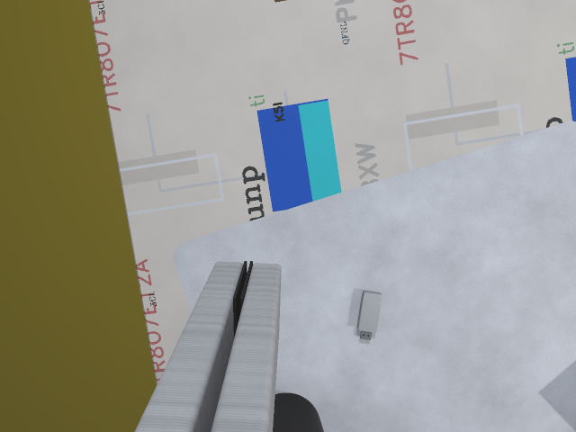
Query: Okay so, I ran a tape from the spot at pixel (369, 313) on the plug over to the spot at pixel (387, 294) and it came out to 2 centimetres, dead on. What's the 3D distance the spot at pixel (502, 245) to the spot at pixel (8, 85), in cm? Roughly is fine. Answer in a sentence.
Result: I get 138 centimetres.
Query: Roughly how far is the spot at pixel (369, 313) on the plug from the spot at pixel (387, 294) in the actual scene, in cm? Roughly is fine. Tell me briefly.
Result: Straight line: 2 centimetres.
